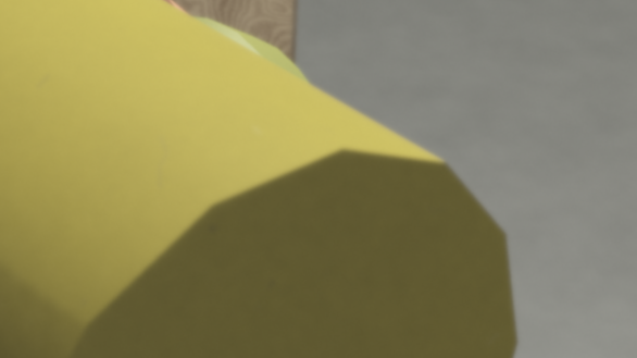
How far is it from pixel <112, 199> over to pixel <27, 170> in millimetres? That's roughly 10 millimeters.
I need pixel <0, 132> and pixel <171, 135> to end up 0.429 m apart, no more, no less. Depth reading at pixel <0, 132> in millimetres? Roughly 216 millimeters.
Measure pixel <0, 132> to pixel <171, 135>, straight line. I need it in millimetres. It's about 17 millimeters.
